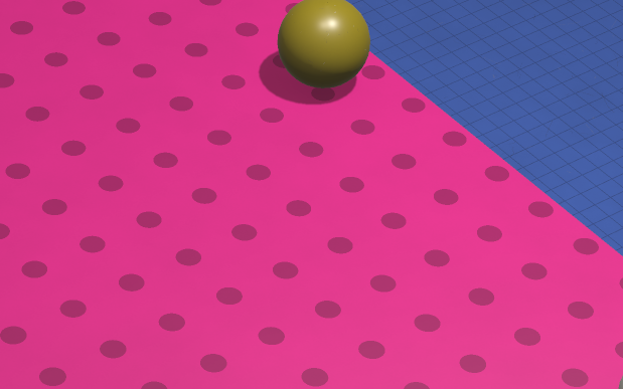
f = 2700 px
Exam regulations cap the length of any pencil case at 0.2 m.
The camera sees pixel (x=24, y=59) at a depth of 1.26 m.
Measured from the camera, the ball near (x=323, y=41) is 1.23 m away.
